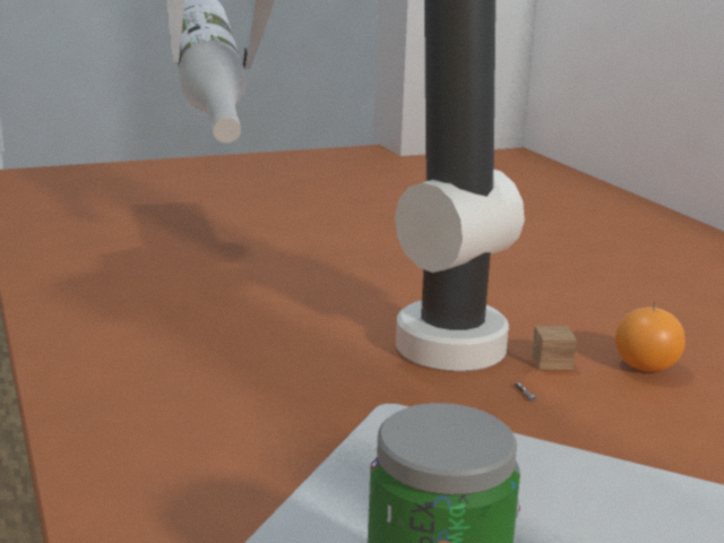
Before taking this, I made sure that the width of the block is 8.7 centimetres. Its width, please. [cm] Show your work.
Physical size ≈ 8.7 cm (as stated)
No estimate is needed, so the answer is 8.7 cm.
